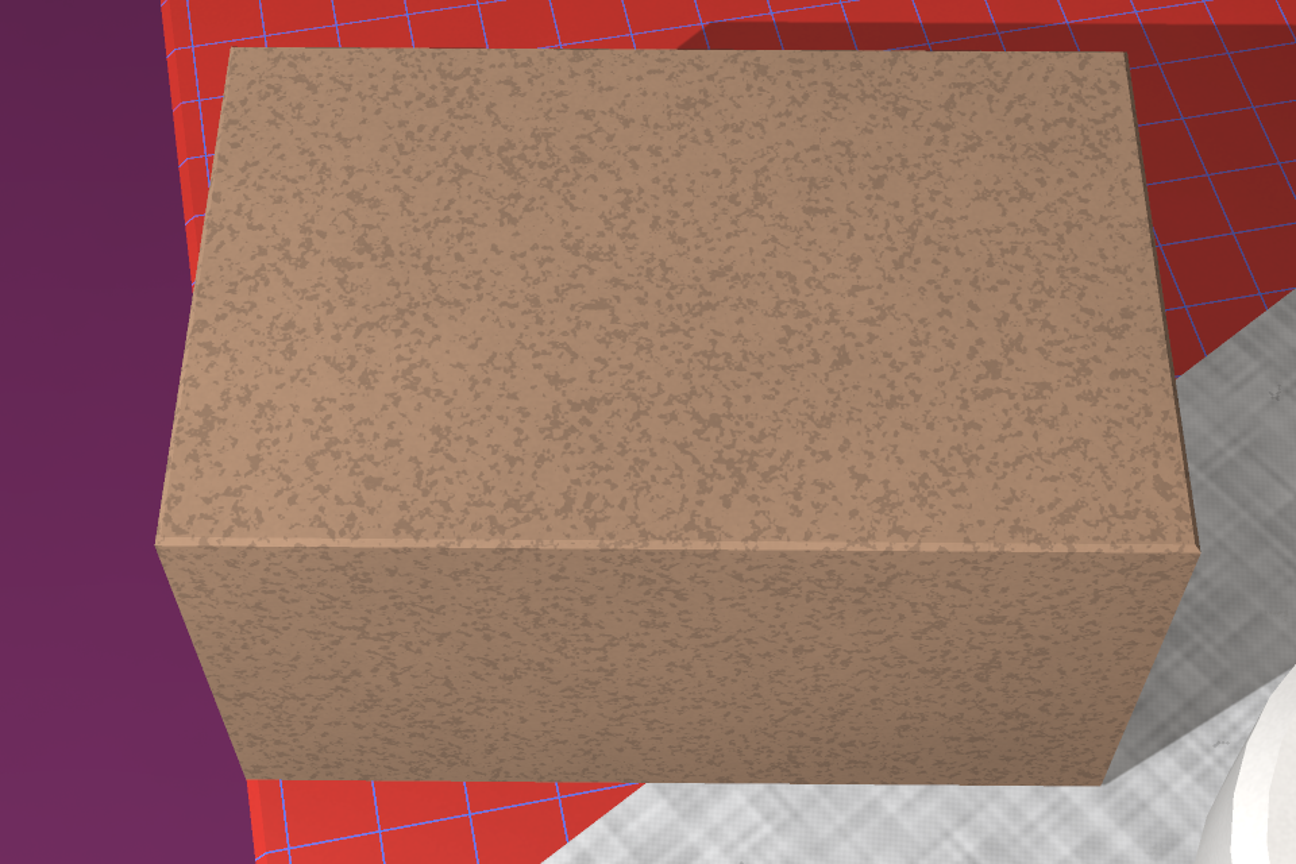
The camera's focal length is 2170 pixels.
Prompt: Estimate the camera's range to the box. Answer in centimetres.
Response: 28.6 centimetres.

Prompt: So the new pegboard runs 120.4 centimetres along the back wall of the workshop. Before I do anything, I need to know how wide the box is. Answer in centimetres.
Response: 13.3 centimetres.

